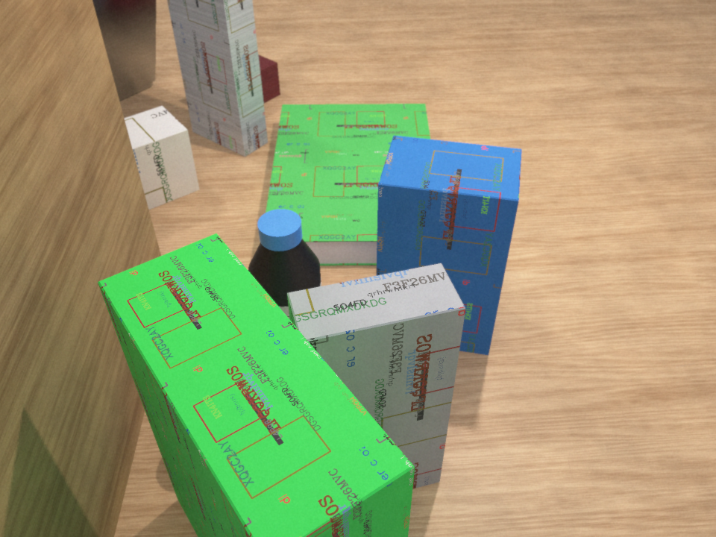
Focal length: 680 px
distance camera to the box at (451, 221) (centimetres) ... 47.6
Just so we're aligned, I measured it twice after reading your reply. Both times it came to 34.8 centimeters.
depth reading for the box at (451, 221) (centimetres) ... 34.8
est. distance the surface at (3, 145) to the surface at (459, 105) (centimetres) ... 46.4
